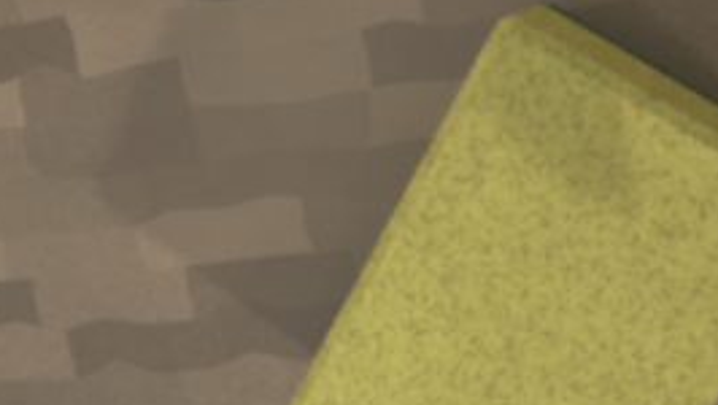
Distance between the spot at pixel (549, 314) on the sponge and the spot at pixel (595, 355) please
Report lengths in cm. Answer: 0.9 cm.
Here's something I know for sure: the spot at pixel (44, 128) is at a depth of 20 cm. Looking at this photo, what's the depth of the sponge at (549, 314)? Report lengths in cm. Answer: 13.5 cm.
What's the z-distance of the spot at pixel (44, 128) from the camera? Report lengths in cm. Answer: 20 cm.
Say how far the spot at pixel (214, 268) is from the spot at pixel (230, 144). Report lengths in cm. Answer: 2.6 cm.
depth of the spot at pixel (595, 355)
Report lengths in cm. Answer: 13.5 cm.
